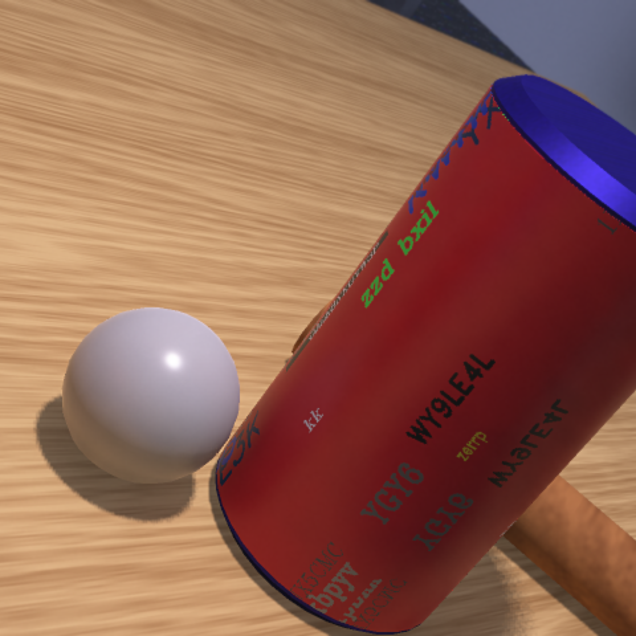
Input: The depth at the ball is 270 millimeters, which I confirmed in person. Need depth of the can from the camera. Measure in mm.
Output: Roughly 259 millimeters.
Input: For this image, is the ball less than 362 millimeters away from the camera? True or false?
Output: True.
